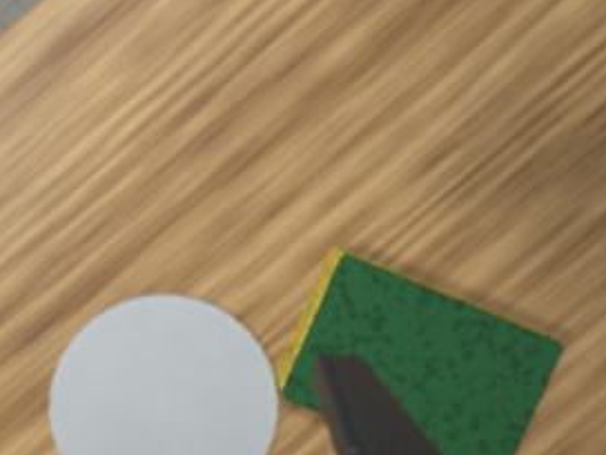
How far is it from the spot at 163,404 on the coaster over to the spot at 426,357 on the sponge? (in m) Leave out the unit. 0.117
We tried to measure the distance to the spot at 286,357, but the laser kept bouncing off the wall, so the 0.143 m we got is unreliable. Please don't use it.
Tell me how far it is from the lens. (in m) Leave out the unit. 0.432
